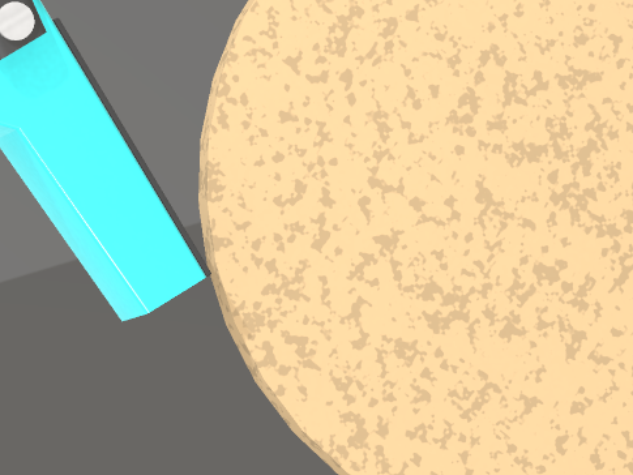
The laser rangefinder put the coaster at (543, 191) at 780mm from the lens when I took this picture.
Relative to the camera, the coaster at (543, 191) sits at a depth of 780mm.
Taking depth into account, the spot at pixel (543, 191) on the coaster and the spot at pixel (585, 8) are 25mm apart.
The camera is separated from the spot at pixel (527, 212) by 779mm.
